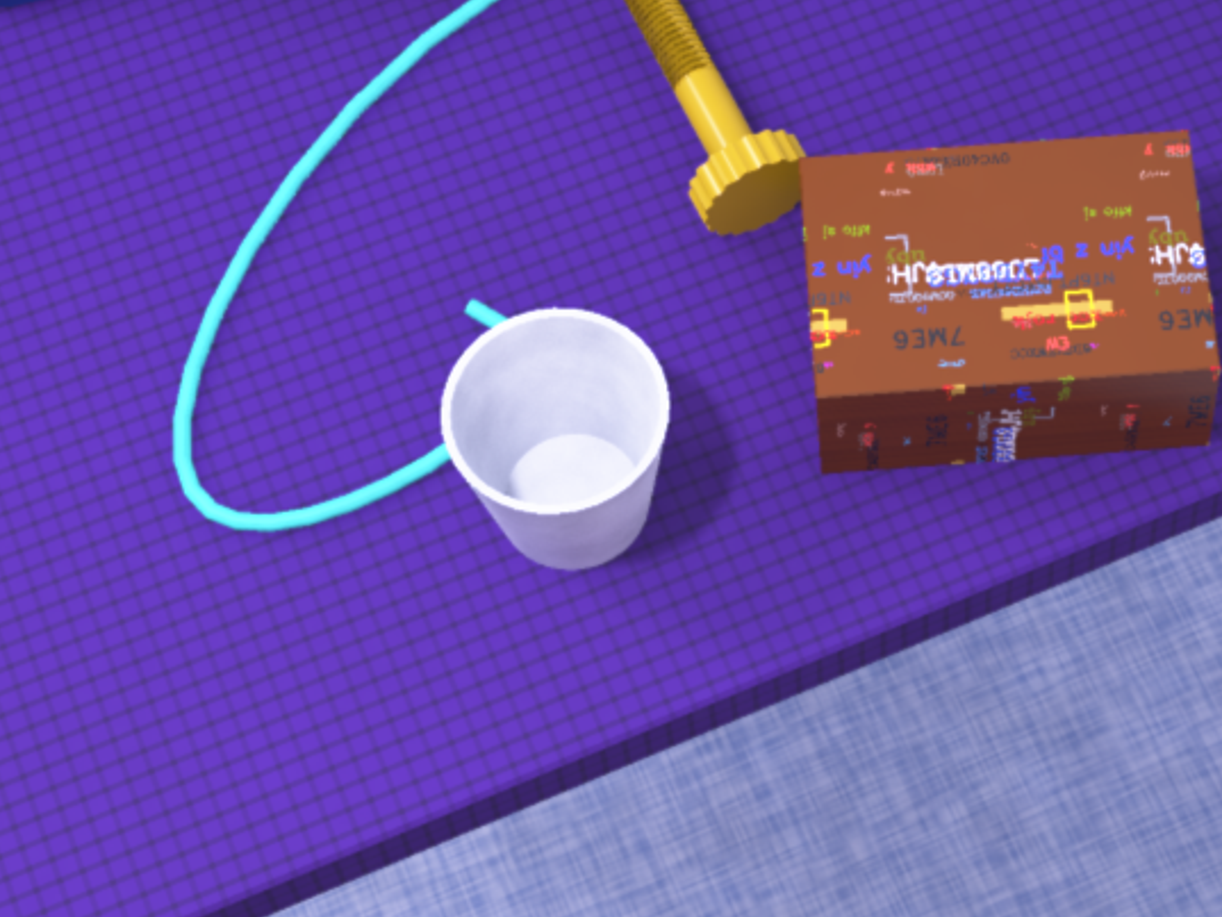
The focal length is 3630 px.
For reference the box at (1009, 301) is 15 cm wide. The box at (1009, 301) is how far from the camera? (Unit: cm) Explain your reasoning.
Actual span = 15.0 cm, as given
Endpoints: (811, 315), (1208, 286)
Apparent span = √((1208 - 811)² + (315 - 286)²) = 398 px
Distance from the camera = focal length × actual span / apparent span = 3630 × 15.0 / 398 = 136.8 cm
